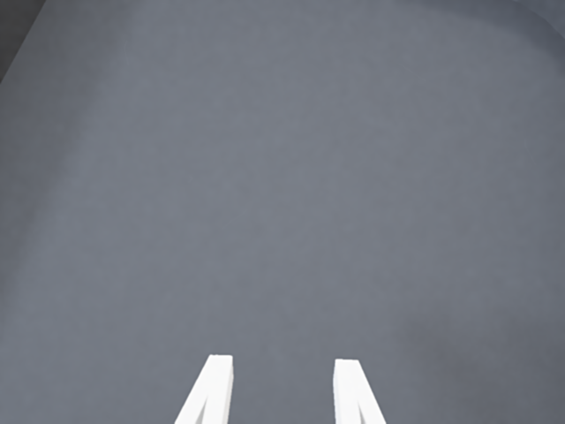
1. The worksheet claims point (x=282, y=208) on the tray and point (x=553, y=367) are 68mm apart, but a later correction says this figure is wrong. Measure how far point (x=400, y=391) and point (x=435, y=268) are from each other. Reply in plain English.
They're about 40mm apart.
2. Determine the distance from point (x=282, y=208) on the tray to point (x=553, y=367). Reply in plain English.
Around 95mm, point to point.
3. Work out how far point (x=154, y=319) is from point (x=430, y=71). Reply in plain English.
About 134mm apart.
